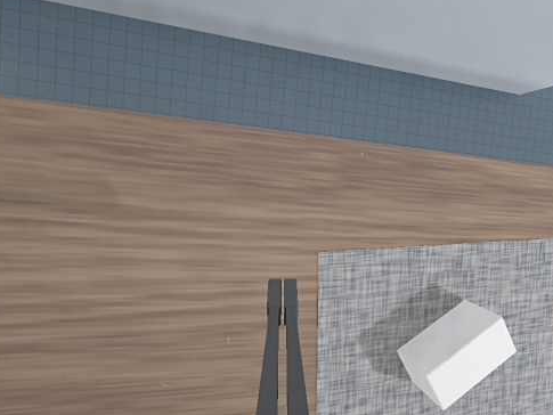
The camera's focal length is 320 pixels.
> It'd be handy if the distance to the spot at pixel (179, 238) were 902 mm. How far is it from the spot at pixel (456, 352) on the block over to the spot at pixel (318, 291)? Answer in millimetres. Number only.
107
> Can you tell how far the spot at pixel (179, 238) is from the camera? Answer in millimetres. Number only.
213
